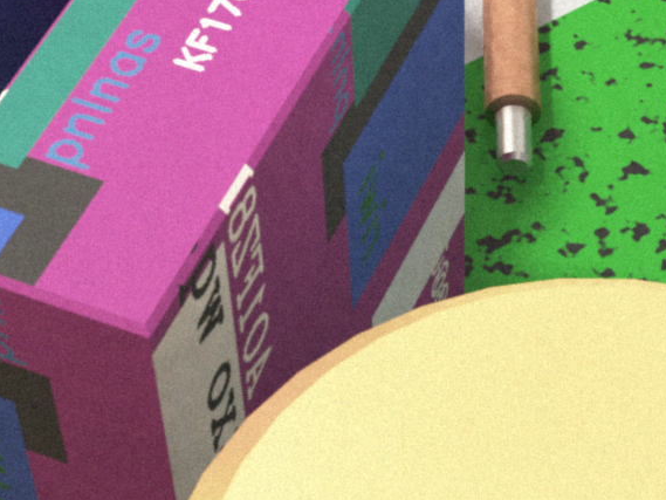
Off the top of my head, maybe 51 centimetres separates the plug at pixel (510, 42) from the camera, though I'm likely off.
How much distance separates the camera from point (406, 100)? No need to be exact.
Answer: 28 centimetres
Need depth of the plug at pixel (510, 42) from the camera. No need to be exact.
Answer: 37 centimetres
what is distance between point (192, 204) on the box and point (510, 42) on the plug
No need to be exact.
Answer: 14 centimetres
